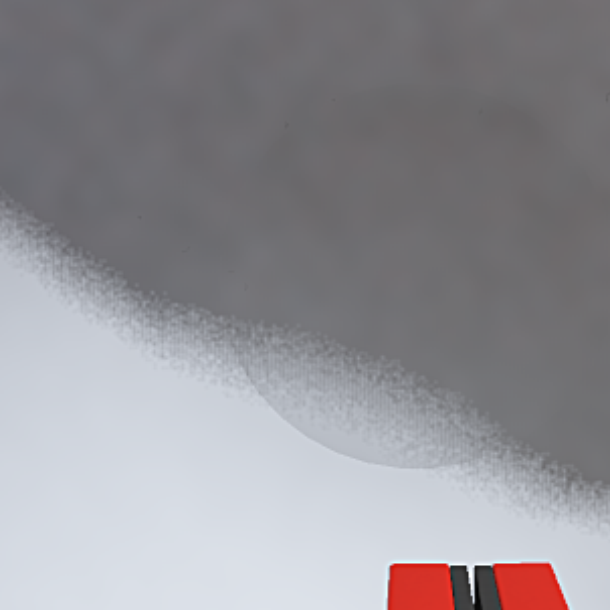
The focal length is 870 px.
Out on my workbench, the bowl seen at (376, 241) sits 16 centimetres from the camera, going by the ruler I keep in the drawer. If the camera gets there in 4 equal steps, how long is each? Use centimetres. 4
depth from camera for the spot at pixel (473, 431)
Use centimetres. 16.8
